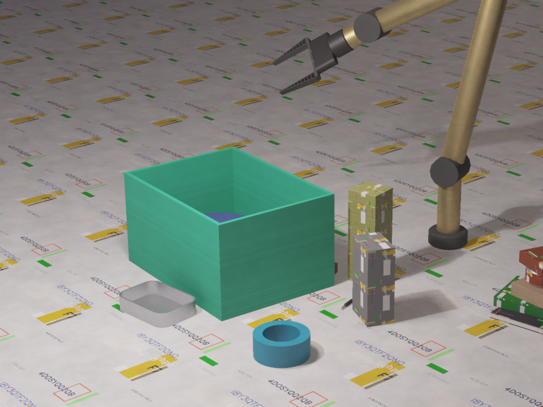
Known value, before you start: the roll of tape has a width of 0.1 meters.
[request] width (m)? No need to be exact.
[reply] 0.1 meters
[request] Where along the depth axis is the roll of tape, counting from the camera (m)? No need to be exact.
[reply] about 2.3 meters
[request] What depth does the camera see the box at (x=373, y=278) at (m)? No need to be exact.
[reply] about 2.4 meters
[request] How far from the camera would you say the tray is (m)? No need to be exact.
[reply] about 2.6 meters
